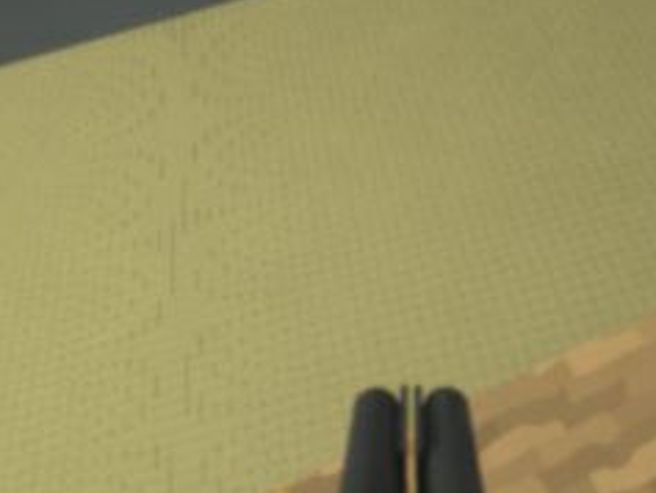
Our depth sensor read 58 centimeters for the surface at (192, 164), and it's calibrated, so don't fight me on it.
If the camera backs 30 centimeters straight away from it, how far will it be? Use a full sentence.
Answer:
It works out to 88 centimeters.
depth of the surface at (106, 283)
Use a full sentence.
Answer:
The range from the camera to the surface at (106, 283) is 53.3 centimeters.
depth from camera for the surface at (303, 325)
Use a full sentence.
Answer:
The surface at (303, 325) has a depth from the camera of 47 centimeters.
